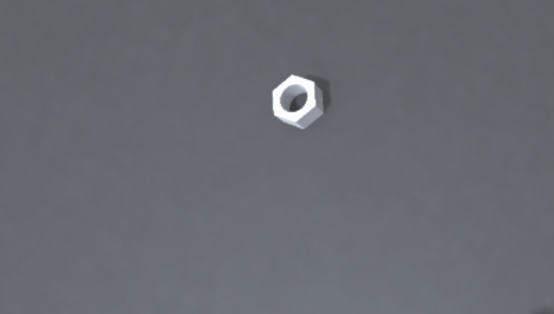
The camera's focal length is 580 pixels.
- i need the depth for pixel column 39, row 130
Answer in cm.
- About 21.8 cm
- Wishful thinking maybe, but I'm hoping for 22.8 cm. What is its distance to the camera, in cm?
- About 21.8 cm
